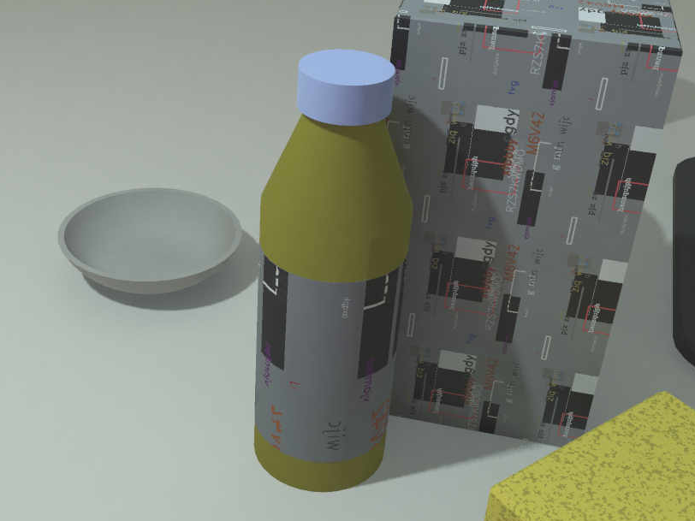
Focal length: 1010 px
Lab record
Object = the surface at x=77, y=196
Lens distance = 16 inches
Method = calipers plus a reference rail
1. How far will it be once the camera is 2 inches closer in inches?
14 inches.
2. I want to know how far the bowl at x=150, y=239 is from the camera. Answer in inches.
Around 14.8 inches.
